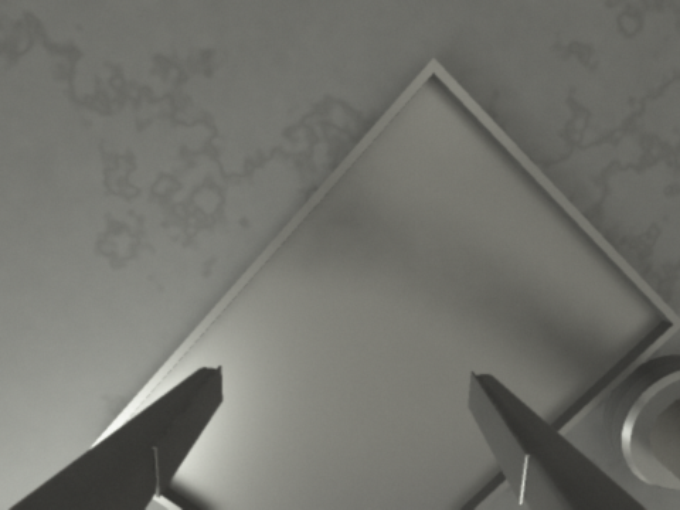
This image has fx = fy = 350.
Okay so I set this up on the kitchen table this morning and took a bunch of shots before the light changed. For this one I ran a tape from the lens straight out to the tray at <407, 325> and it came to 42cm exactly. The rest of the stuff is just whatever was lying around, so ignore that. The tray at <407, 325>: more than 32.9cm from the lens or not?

Yes.

